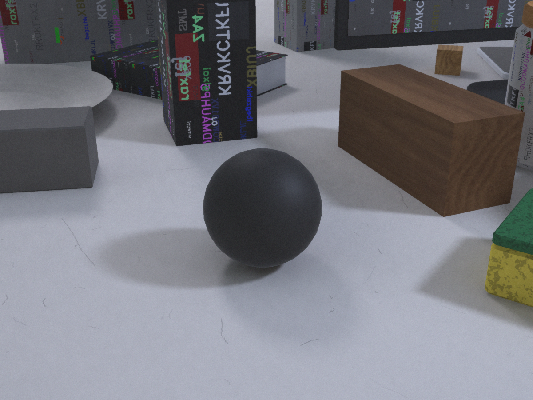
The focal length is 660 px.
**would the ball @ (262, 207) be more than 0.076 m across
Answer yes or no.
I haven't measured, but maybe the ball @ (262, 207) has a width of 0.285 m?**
no

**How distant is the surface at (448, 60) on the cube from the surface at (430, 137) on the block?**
about 0.37 m

